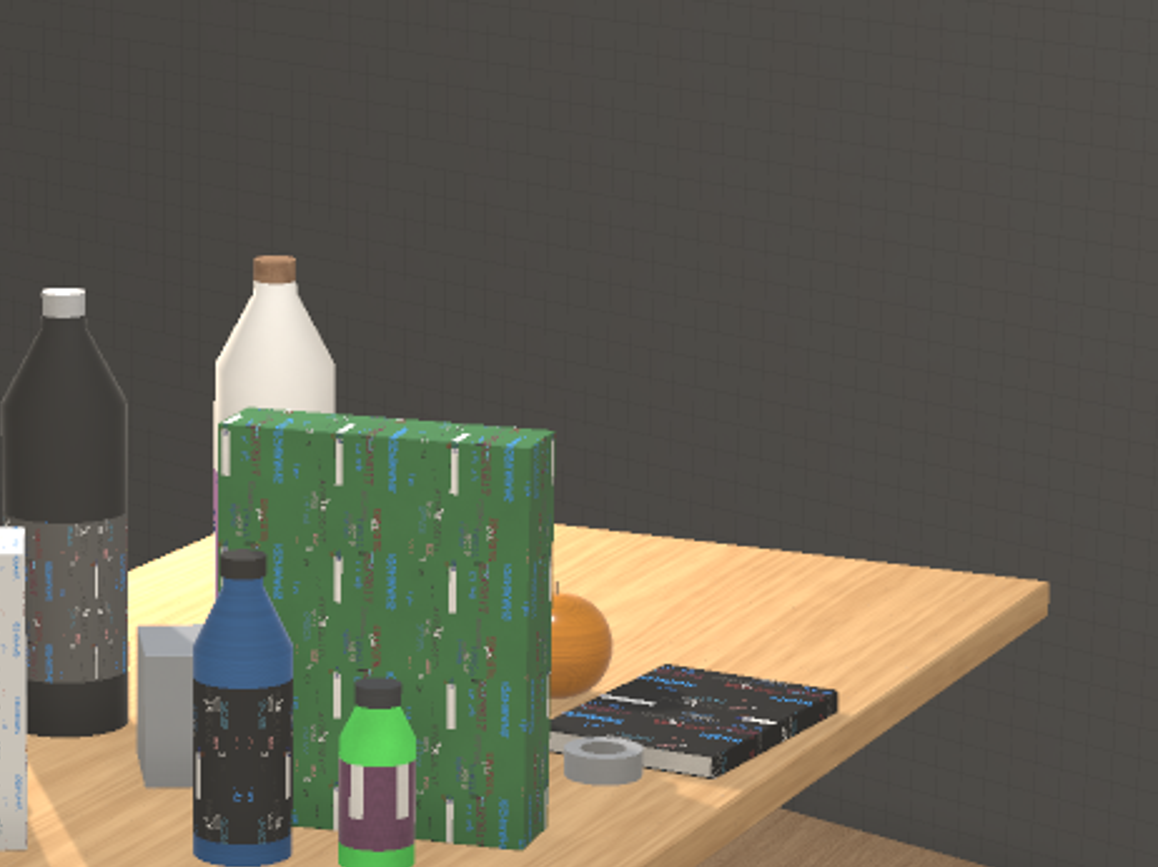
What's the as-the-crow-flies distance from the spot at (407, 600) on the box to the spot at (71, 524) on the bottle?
Roughly 33 cm.
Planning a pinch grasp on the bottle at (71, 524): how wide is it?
Looks like 9 cm.
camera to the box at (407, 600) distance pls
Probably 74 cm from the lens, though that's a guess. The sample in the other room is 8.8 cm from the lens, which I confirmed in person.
Estimated at 289 cm.
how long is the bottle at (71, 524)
close to 31 cm
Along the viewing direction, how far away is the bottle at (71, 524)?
About 312 cm.
